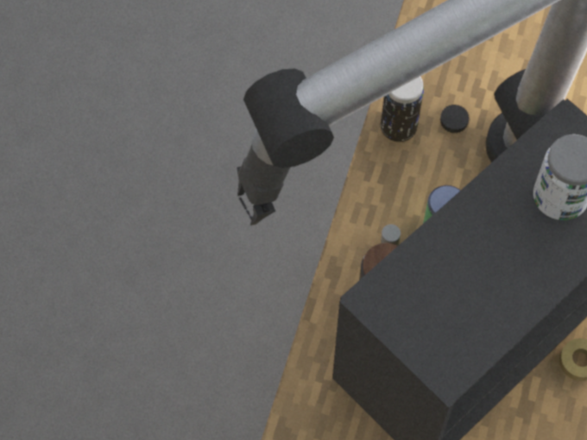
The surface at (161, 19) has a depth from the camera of 3.4 m.
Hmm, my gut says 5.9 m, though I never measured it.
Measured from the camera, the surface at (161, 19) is 3.4 m away.
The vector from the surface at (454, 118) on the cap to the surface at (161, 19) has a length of 1.1 m.
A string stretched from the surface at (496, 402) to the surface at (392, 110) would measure 0.5 m.
